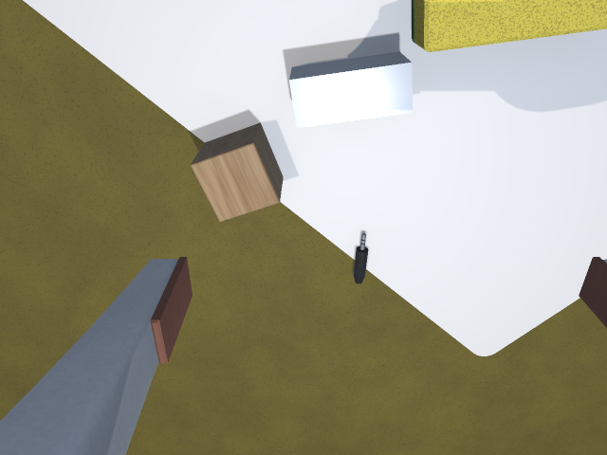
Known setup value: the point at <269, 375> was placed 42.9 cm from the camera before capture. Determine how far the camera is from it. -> 42.9 cm
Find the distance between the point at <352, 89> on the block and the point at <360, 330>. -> 22.4 cm
